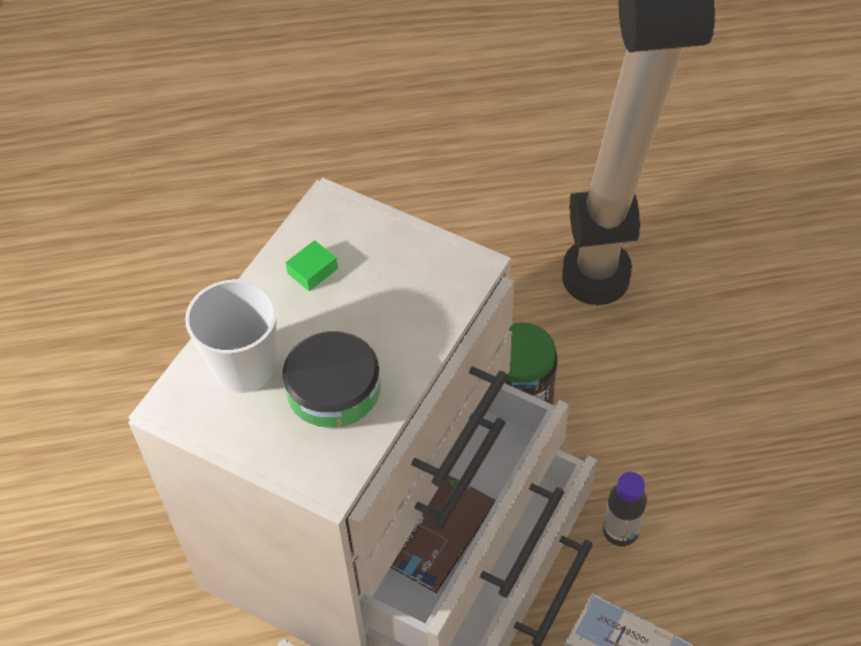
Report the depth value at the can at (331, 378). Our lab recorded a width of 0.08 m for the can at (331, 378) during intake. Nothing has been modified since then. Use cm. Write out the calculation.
Actual size = 8.0 cm (given)
Edges: (283, 379), (380, 379)
Apparent size = 380 - 283 = 97 px
Focal length ≈ 1310 px
Distance from the camera = focal length * actual size / apparent size = 1310 * 8.0 / 97 = 108.0 cm
